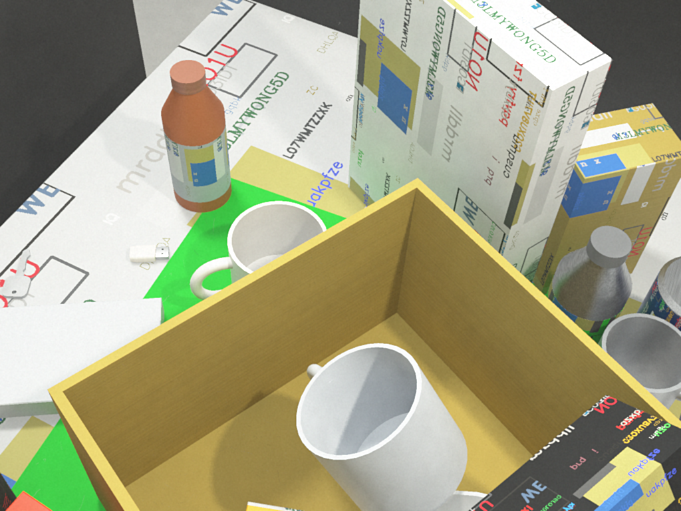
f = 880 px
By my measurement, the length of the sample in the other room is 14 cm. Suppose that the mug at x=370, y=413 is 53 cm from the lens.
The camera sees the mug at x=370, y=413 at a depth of 53 cm.
